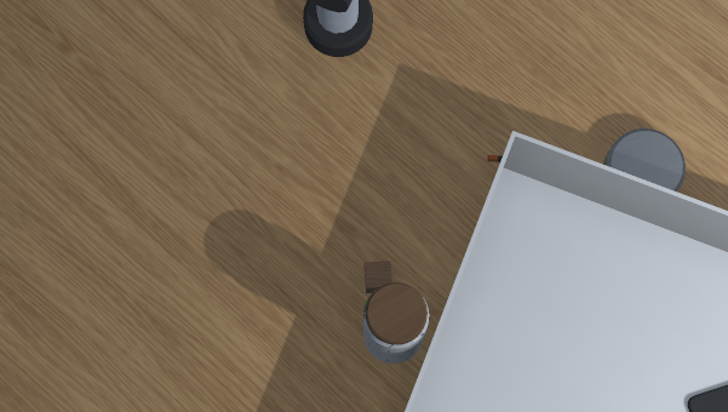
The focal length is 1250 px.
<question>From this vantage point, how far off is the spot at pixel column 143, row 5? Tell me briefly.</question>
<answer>About 1.427m.</answer>
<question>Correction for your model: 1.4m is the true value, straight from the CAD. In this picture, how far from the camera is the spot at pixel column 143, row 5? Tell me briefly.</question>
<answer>It's 1.4m.</answer>
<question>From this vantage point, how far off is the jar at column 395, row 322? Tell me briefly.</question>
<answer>The depth is 1.168m.</answer>
